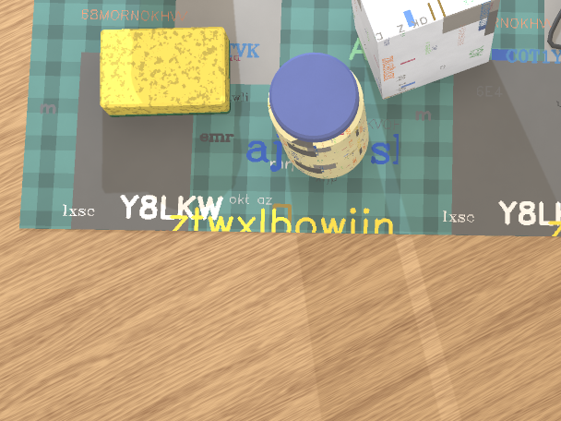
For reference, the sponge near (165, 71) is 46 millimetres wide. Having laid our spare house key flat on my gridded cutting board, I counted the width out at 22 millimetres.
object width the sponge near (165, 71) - 46 millimetres.
